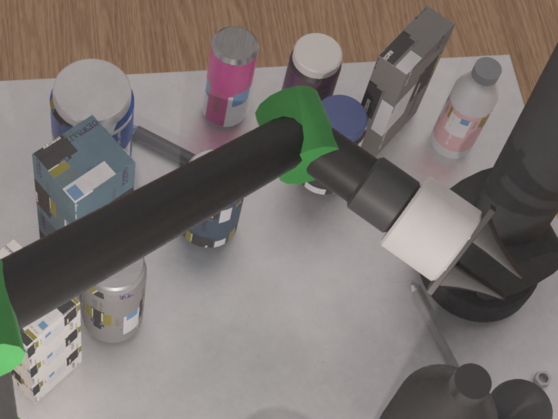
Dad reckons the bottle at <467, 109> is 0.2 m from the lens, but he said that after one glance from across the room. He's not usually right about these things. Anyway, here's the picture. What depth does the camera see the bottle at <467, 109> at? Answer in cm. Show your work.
True span ≈ 5.0 cm
Edge pixels: (448, 97), (488, 117)
Span in the image = sqrt((488 - 448)^2 + (117 - 97)^2) = 45 px
Focal length ≈ 1160 px
Depth = focal length * true span / span in the image = 1160 * 5.0 / 45 = 128.9 cm
